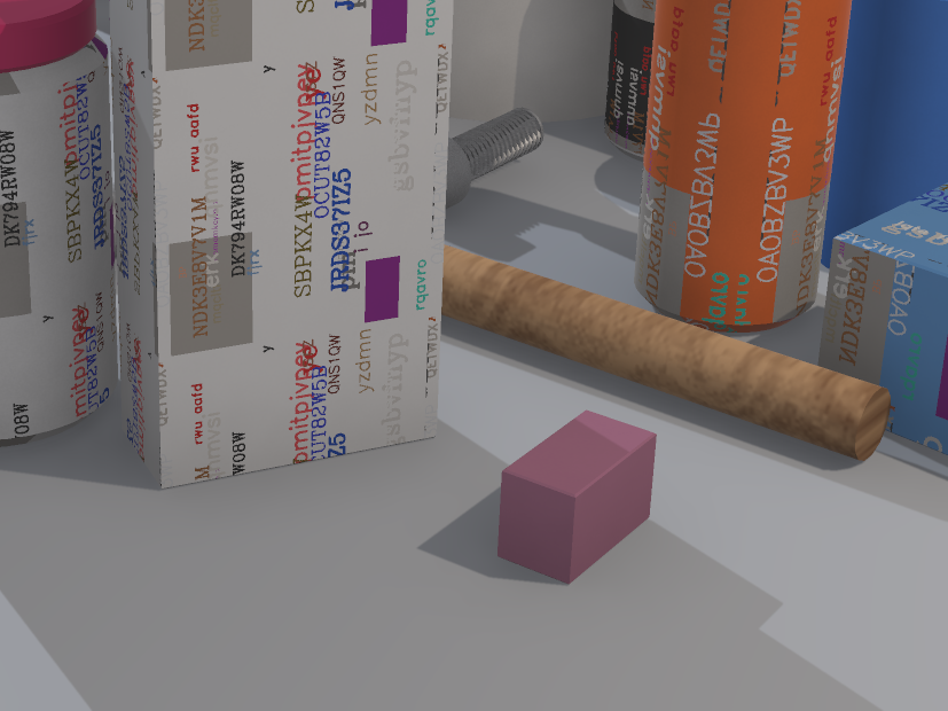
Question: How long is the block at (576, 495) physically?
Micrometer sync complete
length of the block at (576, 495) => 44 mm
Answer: 44 mm

